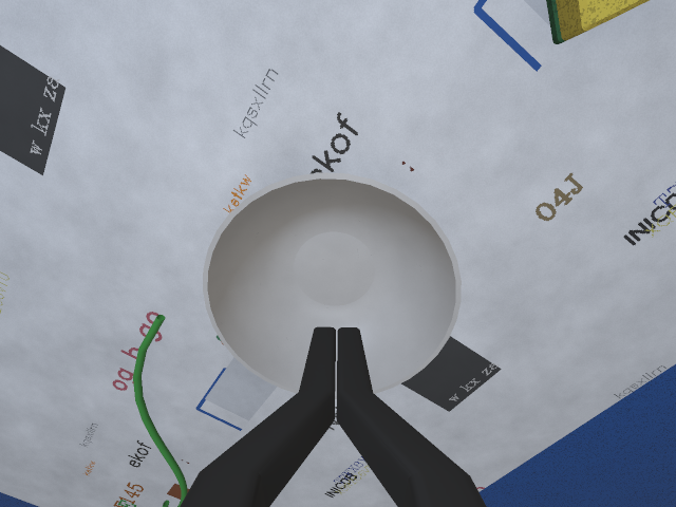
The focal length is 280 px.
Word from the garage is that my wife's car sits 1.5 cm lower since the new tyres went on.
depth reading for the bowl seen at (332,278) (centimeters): 22
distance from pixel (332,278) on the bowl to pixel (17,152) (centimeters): 24
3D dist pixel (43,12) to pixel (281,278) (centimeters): 21
